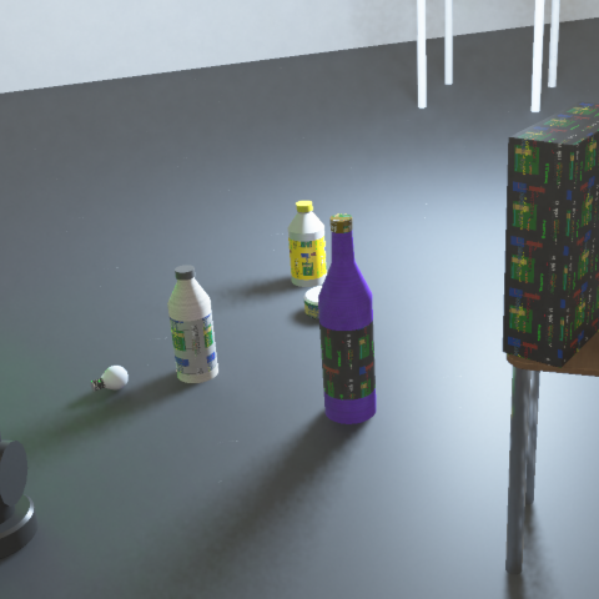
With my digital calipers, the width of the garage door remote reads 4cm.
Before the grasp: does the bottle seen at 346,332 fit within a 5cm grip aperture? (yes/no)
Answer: No
